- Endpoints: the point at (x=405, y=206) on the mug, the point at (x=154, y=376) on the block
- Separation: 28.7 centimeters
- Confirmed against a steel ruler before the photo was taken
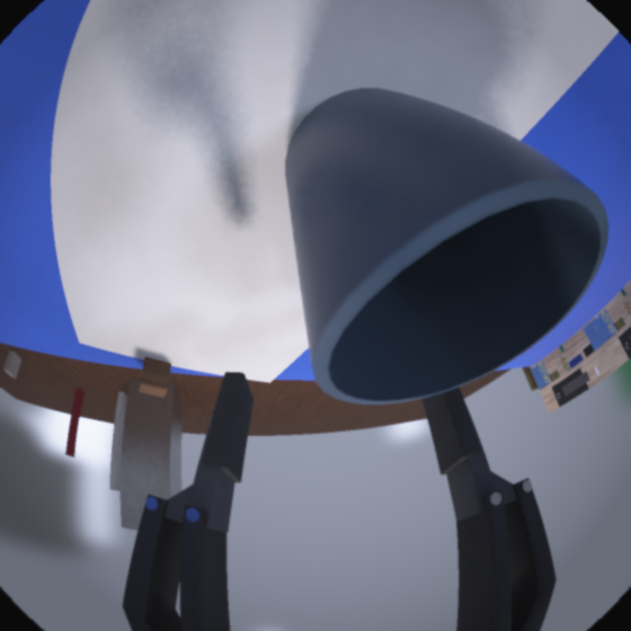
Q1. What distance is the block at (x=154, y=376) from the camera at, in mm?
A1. 236 millimetres

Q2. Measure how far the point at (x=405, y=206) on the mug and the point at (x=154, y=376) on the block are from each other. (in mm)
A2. 287 millimetres

